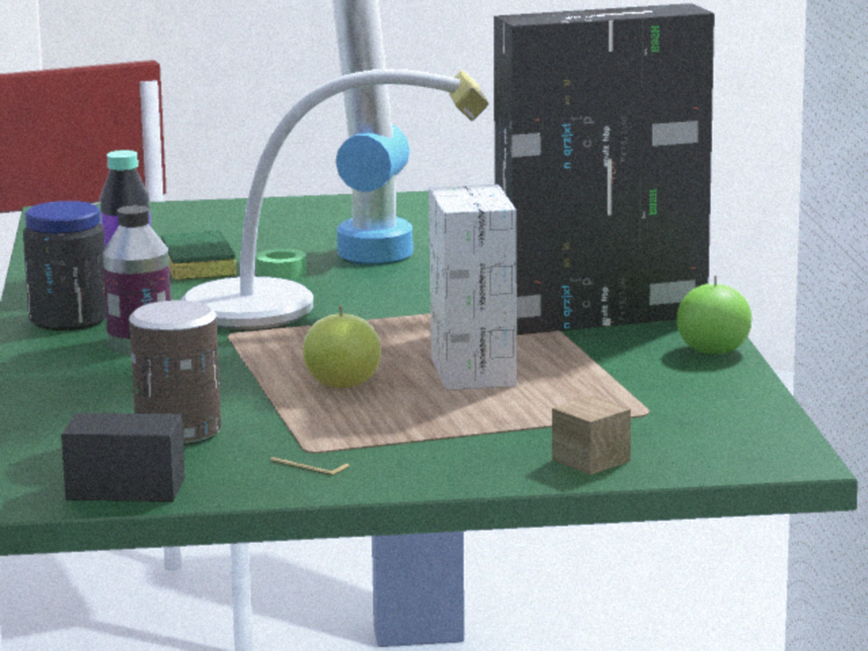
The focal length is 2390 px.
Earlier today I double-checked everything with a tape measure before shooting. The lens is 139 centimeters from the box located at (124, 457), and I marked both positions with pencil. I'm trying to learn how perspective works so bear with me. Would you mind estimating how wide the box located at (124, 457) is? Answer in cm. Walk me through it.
Distance from the camera ~ 139.0 cm (your figure)
Endpoints: (62, 456), (183, 458)
Span in the image = sqrt((183 - 62)**2 + (458 - 456)**2) = 121 px
True span = distance from the camera * span in the image / focal length = 139.0 * 121 / 2390 = 7.0 cm
